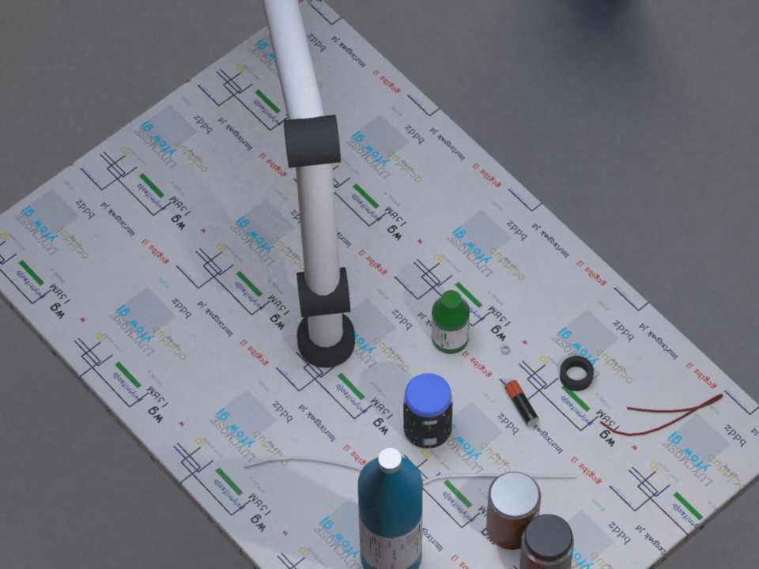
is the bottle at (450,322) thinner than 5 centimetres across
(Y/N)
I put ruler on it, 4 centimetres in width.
Y
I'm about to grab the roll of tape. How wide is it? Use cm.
approximately 4 centimetres
